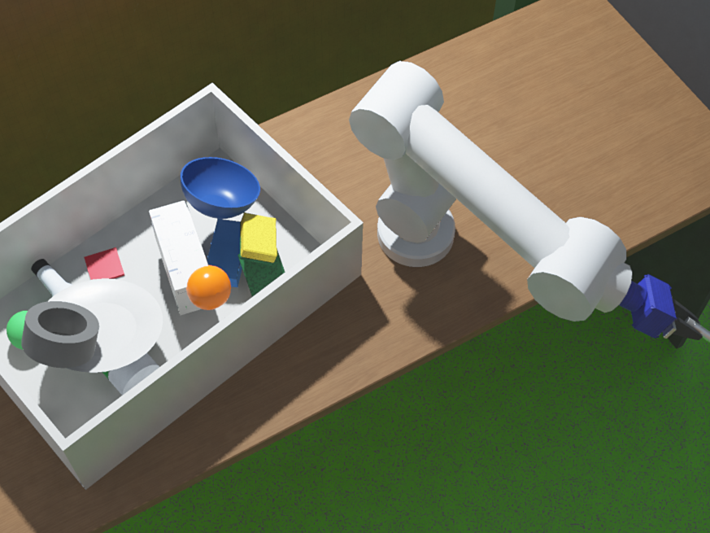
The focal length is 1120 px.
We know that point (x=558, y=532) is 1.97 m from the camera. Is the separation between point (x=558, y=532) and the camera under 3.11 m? Yes.
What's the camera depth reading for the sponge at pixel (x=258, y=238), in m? 1.49 m.
